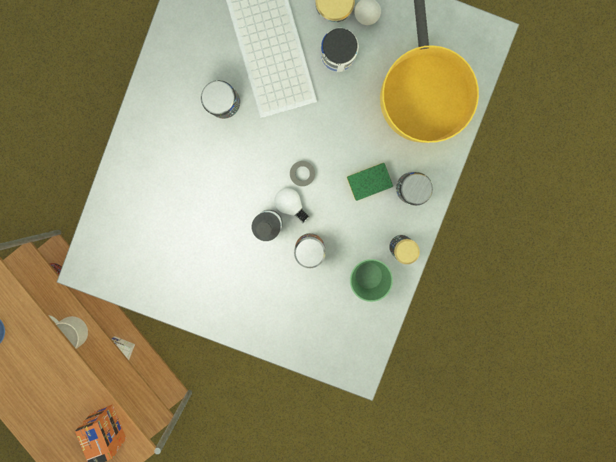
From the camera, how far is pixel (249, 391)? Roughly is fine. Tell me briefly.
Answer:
The depth of pixel (249, 391) is 10ft.
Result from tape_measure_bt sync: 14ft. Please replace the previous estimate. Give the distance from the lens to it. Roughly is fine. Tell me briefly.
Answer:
The camera sees pixel (249, 391) at a depth of 14ft.
